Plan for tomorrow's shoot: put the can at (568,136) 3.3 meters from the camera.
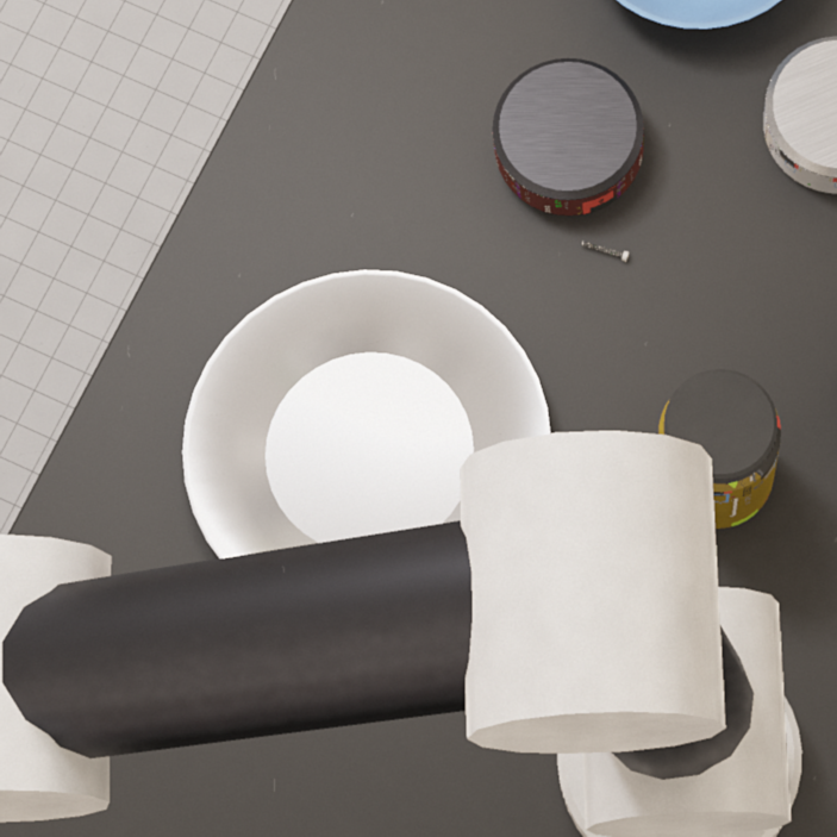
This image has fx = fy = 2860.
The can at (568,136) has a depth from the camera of 1.6 meters.
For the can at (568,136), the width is 0.08 meters.
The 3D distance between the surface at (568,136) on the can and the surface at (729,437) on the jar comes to 0.23 meters.
